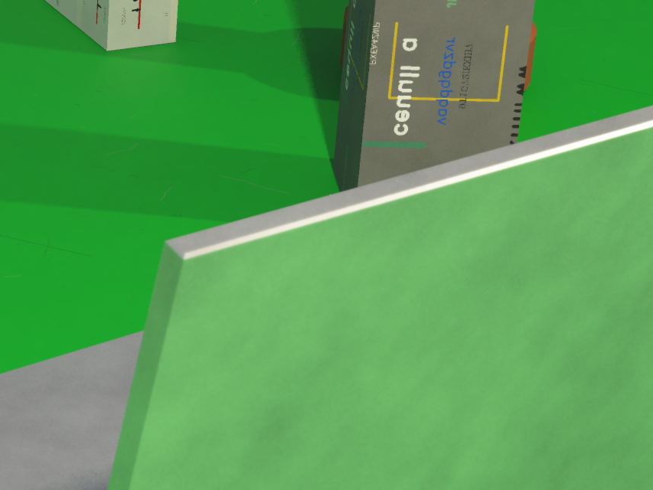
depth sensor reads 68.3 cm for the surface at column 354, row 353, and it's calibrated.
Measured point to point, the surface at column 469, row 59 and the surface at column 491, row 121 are 3.2 cm apart.
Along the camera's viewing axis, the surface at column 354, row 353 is 68.3 cm out.
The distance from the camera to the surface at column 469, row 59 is 112.4 cm.
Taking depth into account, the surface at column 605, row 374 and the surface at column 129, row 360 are 27.8 cm apart.
